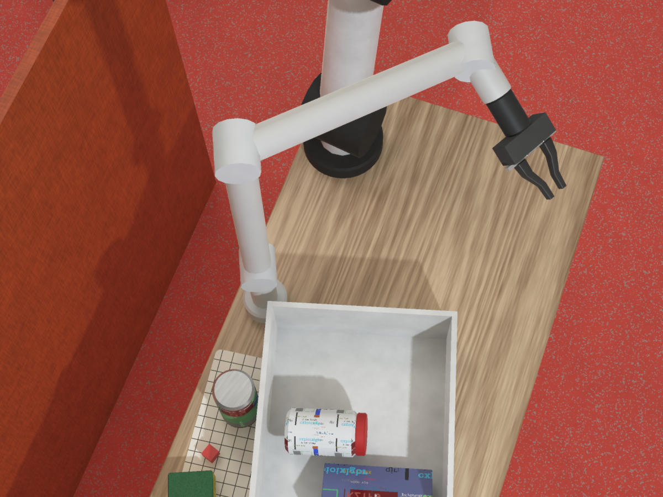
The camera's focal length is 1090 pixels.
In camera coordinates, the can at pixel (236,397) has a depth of 1.67 metres.
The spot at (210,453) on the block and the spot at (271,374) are 0.16 metres apart.
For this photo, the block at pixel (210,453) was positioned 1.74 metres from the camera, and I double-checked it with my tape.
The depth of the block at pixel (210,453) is 1.74 metres.
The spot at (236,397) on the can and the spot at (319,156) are 0.48 metres apart.
